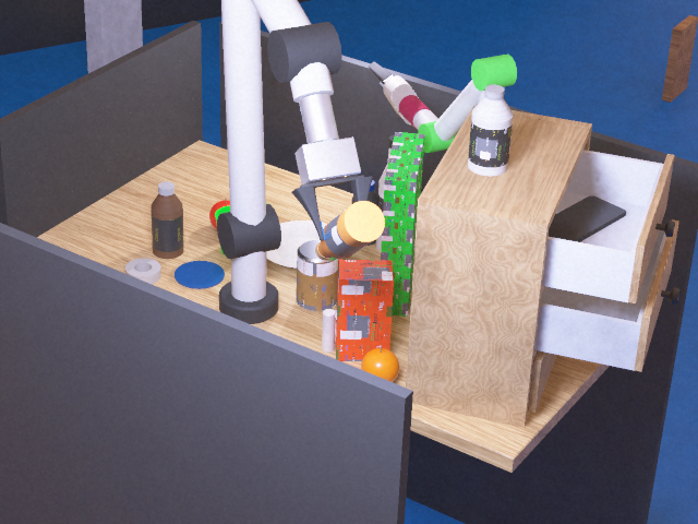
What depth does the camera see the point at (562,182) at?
2.5m
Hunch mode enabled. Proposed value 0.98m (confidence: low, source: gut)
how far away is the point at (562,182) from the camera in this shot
2.5m
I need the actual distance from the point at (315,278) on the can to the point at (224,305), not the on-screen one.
0.17m
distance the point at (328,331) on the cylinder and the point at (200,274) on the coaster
0.34m
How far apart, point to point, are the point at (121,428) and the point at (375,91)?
1.07m
